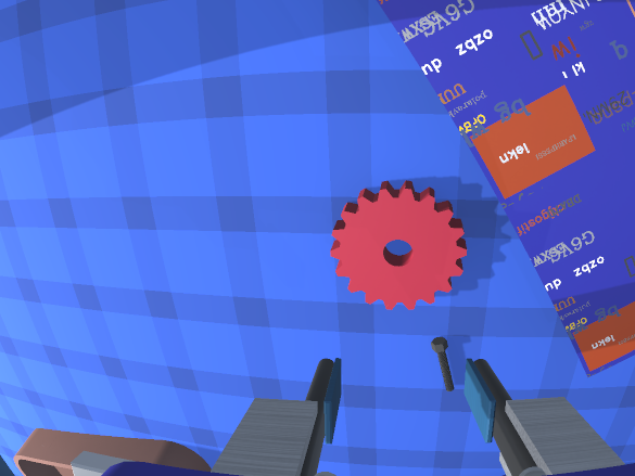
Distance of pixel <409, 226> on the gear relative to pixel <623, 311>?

Roughly 8.5 cm in a straight line.

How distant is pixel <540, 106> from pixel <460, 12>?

Roughly 3.5 cm in a straight line.

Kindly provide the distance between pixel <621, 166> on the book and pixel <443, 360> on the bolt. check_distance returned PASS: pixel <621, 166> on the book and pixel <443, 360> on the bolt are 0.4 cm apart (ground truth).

That 0.4 cm doesn't fit this picture. I'd estimate 11.5 cm.

